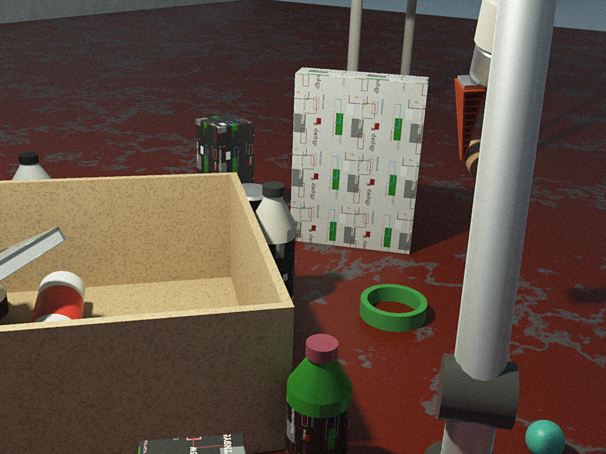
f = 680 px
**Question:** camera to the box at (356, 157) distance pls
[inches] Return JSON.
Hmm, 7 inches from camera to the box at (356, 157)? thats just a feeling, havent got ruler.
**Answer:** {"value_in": 44}

